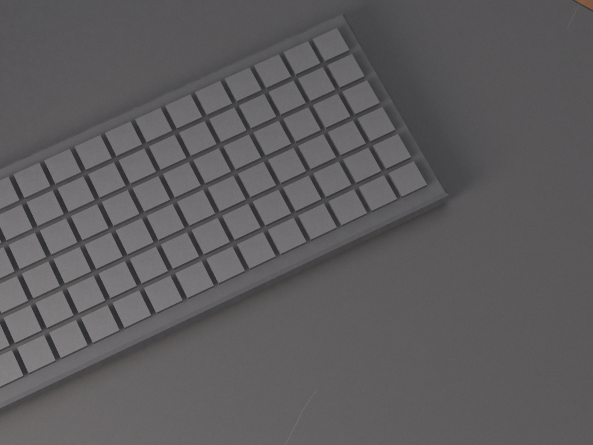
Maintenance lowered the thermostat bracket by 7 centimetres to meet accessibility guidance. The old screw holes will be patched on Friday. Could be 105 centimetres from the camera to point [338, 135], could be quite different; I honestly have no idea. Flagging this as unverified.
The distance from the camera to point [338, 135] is 89 centimetres.
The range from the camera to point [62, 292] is 86 centimetres.
